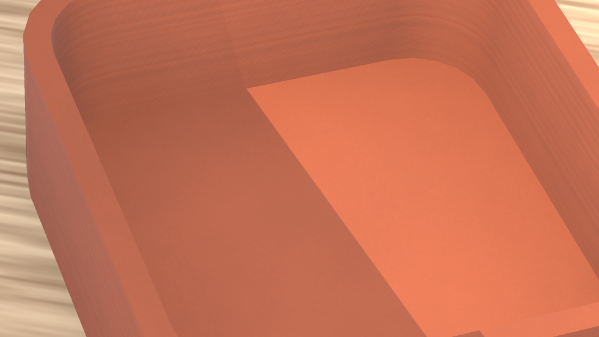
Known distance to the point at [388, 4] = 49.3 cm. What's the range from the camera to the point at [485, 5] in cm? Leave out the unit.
48.7

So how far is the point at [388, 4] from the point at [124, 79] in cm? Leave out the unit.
5.6

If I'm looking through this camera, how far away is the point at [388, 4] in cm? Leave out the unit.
49.3

